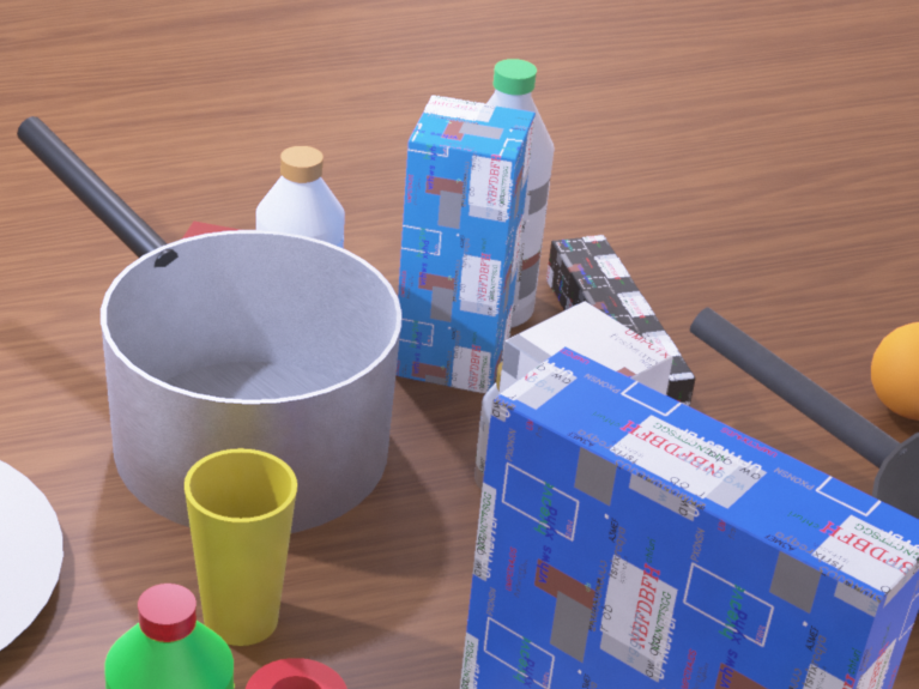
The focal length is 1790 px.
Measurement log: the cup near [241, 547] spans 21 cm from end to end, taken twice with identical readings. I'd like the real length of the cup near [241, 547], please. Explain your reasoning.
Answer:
True size ~ 21.0 cm (from the question)
Answer: 21.0 cm
